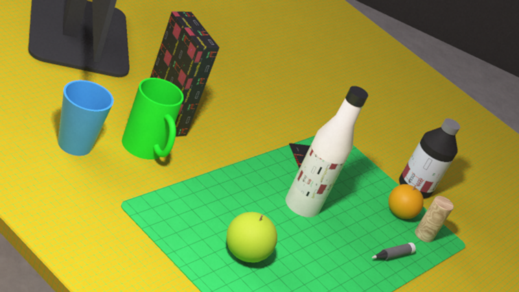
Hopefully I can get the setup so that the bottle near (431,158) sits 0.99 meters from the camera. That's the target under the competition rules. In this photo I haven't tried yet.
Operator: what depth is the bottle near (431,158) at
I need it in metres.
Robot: 1.56 meters.
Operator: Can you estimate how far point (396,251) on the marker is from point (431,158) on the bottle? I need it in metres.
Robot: 0.21 meters.
